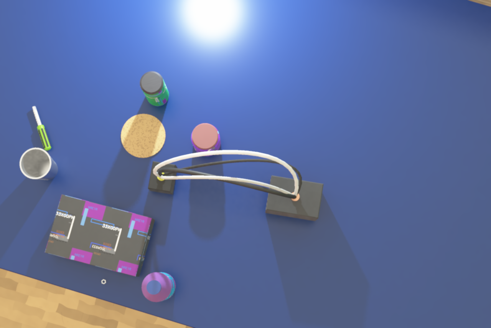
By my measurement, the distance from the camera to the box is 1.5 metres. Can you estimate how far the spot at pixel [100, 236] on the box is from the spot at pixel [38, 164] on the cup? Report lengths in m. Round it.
Measured in 3D, the distance from the spot at pixel [38, 164] on the cup to the spot at pixel [100, 236] on the box is 0.2 metres.
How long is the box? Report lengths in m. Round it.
The longest visible dimension of the box is 0.2 metres.
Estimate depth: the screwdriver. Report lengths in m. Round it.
Relative to the camera, the screwdriver sits at a depth of 1.6 metres.
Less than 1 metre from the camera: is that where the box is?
No
